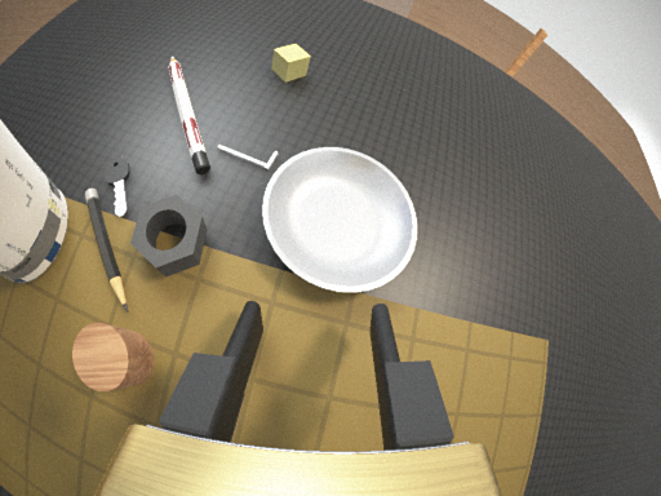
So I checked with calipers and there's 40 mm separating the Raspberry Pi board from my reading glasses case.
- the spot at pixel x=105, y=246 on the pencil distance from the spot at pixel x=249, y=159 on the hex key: 111 mm
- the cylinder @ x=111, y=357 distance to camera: 107 mm
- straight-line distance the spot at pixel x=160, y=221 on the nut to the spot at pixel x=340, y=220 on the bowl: 112 mm
